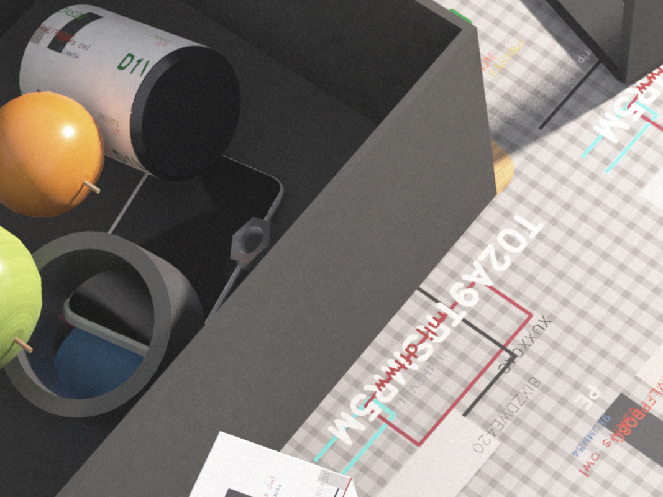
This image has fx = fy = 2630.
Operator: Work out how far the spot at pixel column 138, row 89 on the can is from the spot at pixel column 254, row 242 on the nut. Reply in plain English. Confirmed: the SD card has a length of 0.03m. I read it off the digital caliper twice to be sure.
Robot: It's about 0.11m.
